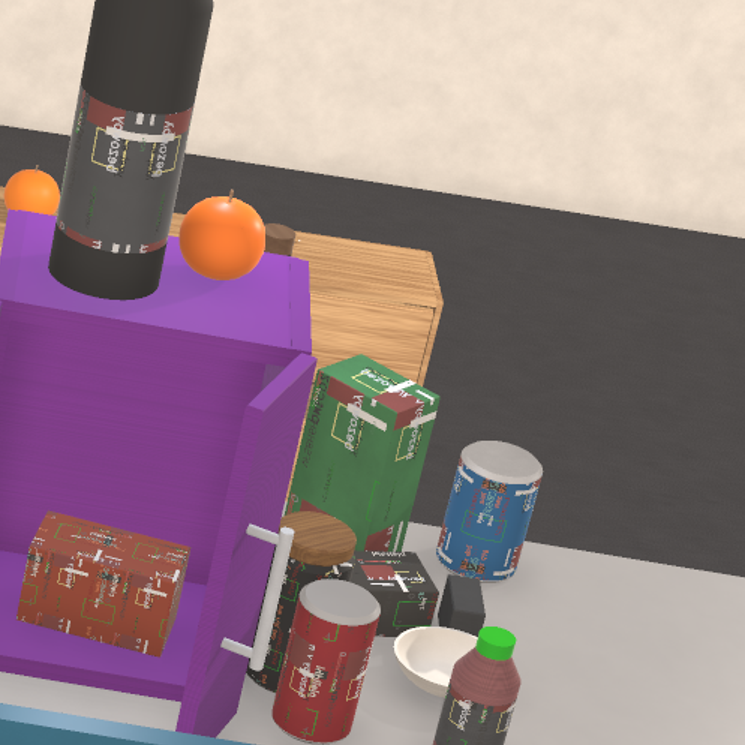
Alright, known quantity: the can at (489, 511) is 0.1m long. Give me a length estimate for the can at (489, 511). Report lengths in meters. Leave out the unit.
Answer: 0.1
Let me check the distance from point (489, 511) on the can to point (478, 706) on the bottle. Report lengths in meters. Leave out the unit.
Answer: 0.26
